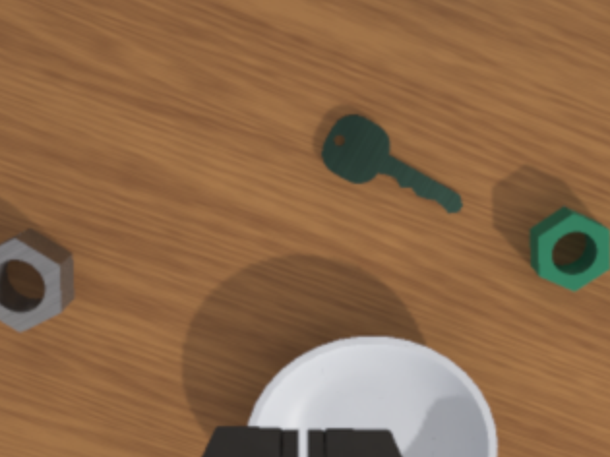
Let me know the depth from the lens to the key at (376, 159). 30.3 cm
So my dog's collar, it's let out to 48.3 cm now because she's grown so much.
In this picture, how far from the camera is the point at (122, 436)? 33.5 cm
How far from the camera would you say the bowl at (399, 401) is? 32.4 cm
